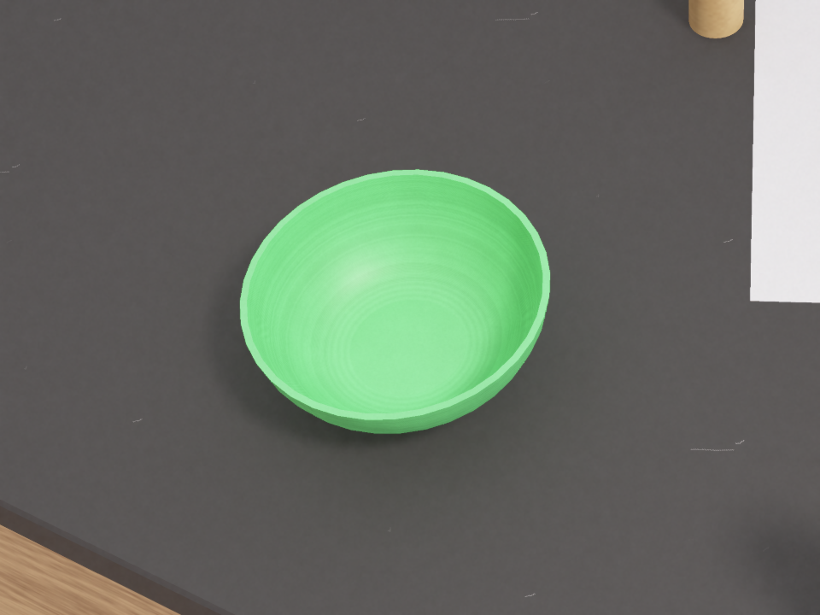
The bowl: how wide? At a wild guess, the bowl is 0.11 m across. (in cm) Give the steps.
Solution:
Distance from the camera ~ 68.0 cm
Edge pixels: (240, 301), (547, 301)
Size in pixels = 547 - 240 = 307 px
Focal length ~ 1620 px
True size = distance from the camera * size in pixels / focal length = 68.0 * 307 / 1620 = 12.9 cm
